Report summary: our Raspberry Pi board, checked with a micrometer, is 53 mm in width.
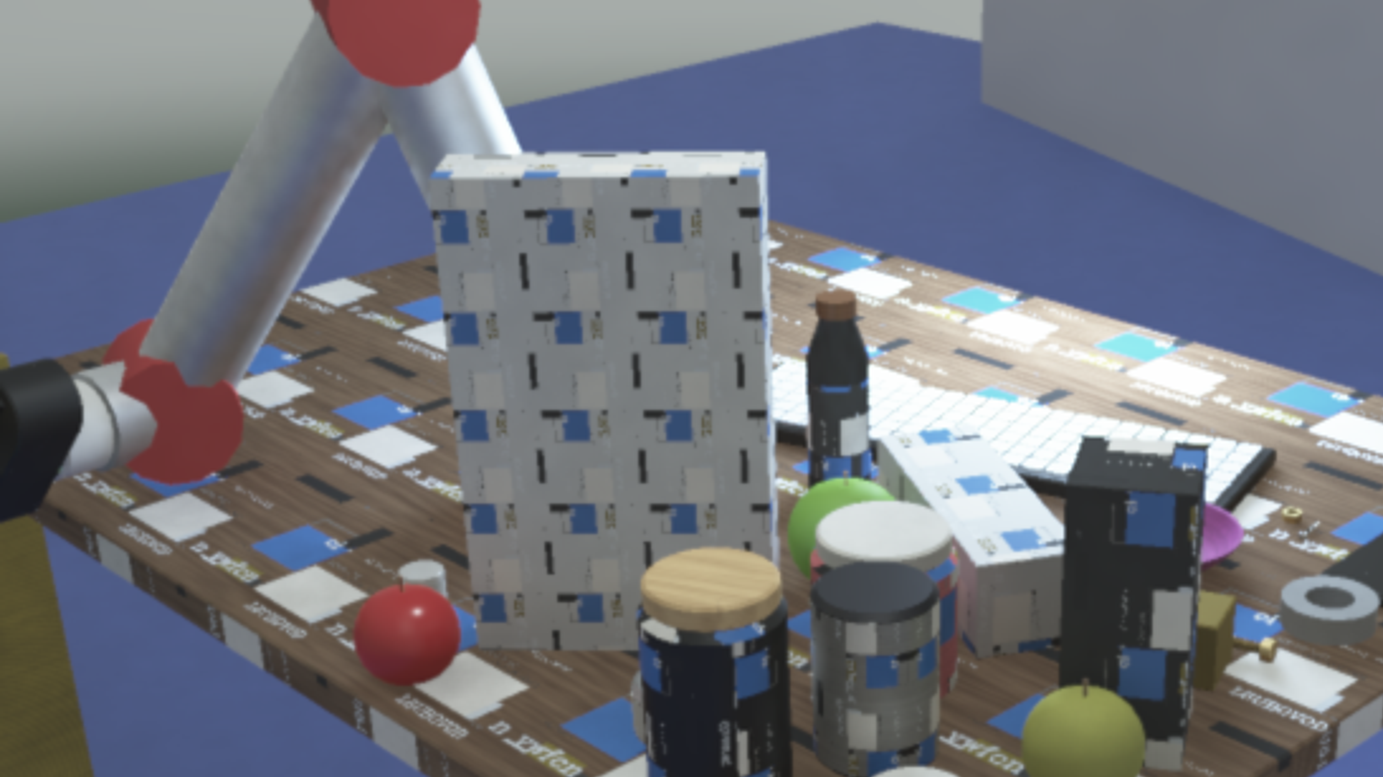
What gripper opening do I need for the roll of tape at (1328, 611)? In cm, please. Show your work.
Depth ≈ 133.7 cm
Edges: (1280, 611), (1376, 611)
Apparent size = 1376 - 1280 = 96 px
Focal length ≈ 2080 px
Physical size = depth · apparent size / focal length = 133.7 · 96 / 2080 = 6.2 cm
